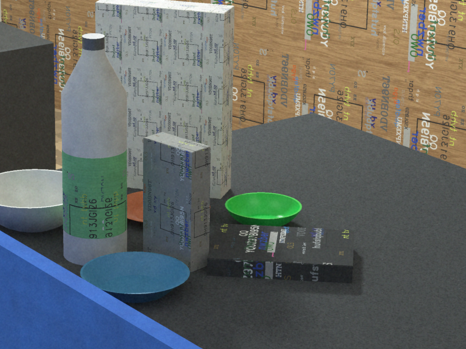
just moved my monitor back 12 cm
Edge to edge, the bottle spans 9 cm.
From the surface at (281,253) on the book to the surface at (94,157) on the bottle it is 28 cm.
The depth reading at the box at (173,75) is 241 cm.
